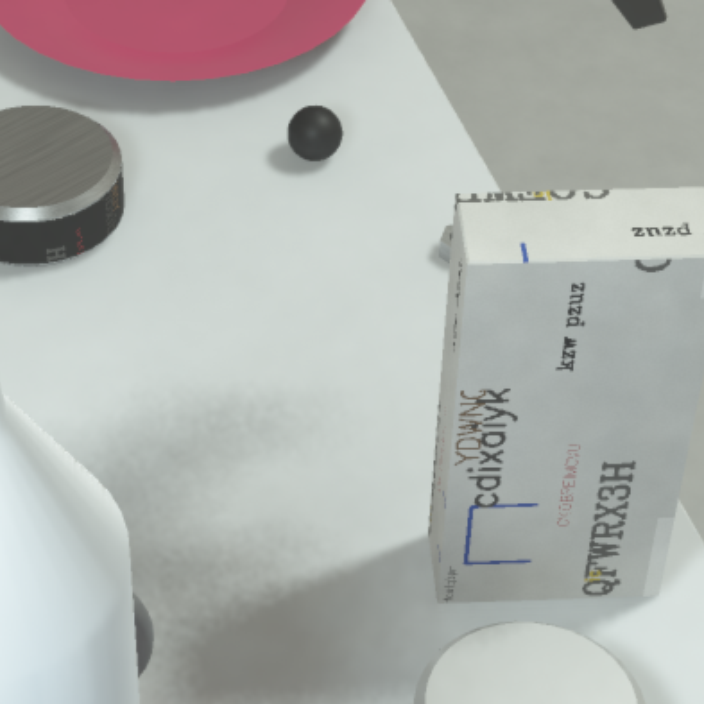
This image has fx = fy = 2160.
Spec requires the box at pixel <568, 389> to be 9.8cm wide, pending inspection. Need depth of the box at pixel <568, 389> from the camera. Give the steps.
Actual size ≈ 9.2 cm
Opposite edges: (441, 384), (695, 404)
Size in pixels = √((695 - 441)² + (404 - 384)²) = 255 px
Distance from the camera = focal length × actual size / size in pixels = 2160 × 9.2 / 255 = 77.9 cm
